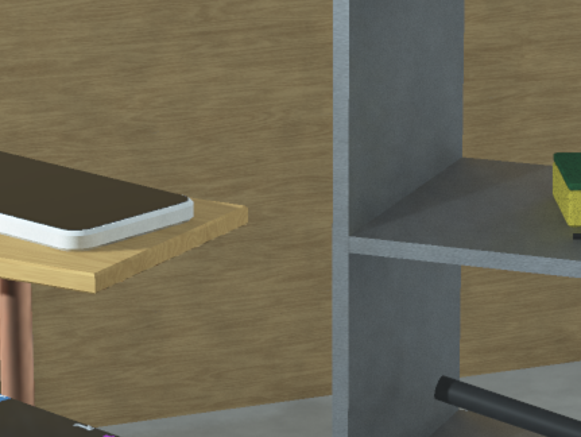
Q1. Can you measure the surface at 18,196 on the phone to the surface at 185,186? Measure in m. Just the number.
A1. 2.99

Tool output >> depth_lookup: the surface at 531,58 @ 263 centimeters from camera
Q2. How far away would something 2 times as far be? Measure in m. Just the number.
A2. 5.26

